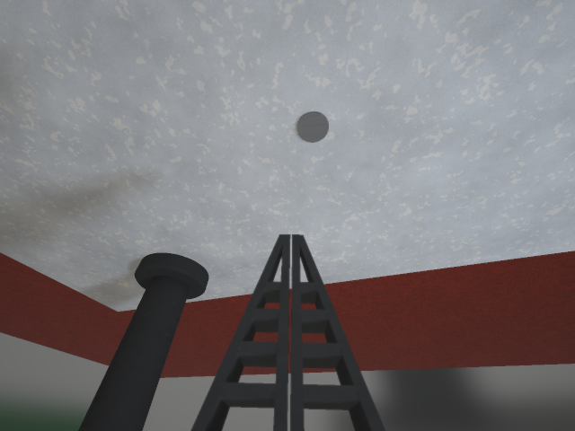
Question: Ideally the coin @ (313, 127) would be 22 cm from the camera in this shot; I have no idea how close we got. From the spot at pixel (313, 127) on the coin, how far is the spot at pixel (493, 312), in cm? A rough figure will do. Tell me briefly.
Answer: Estimated: 273 cm.

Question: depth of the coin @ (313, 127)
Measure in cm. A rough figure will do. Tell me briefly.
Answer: Around 18 cm.

